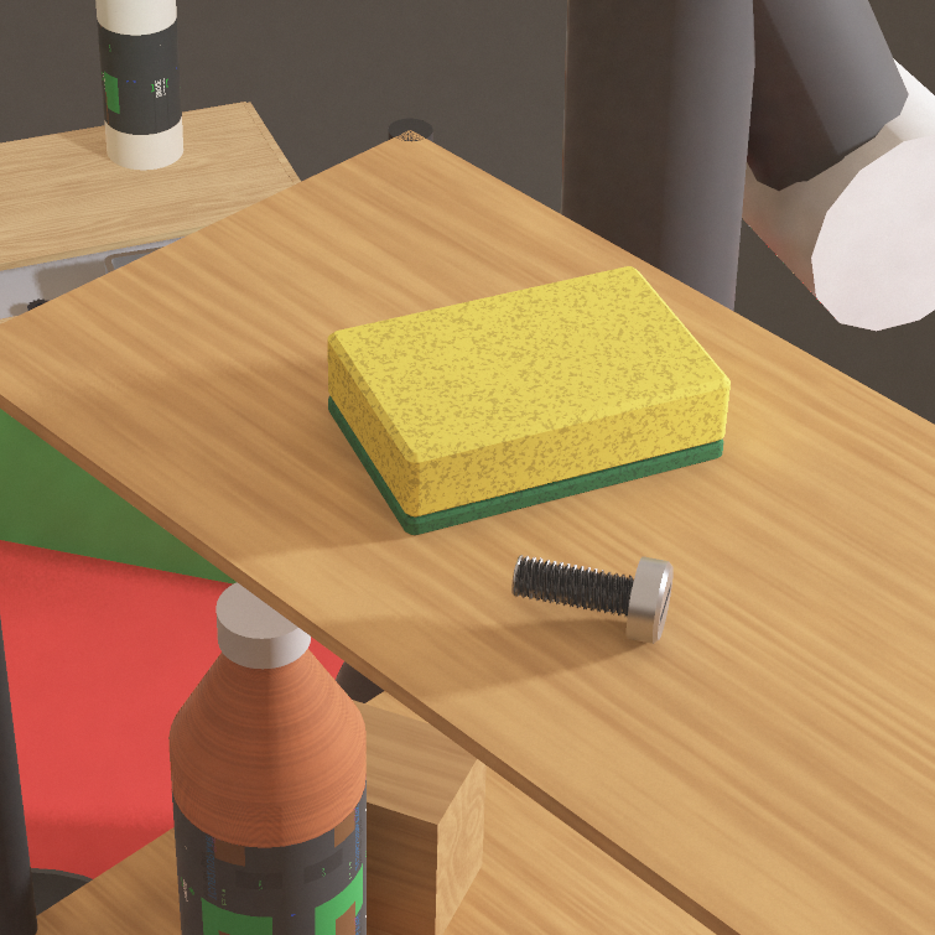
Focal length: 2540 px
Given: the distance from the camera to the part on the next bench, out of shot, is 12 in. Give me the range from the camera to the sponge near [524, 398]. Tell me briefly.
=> The sponge near [524, 398] sits 28.6 in from the camera.
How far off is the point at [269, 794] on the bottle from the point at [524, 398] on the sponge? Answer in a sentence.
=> In the real scene, the point at [524, 398] on the sponge and the point at [269, 794] on the bottle are separated by 6.9 in, point to point.
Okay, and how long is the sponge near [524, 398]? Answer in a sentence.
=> The span of the sponge near [524, 398] along its longest direction is 4.3 in.
